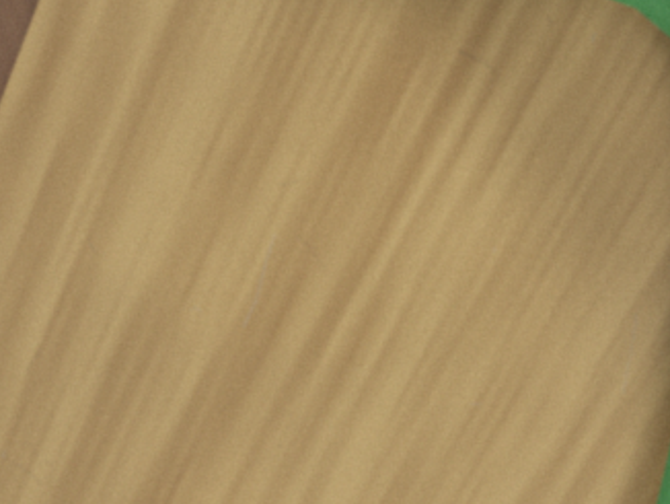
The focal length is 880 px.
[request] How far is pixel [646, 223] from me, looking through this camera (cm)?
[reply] 20 cm.
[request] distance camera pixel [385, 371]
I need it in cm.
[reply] 21.2 cm.
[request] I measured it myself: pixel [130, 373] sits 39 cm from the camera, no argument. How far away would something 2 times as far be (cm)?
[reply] 78 cm.
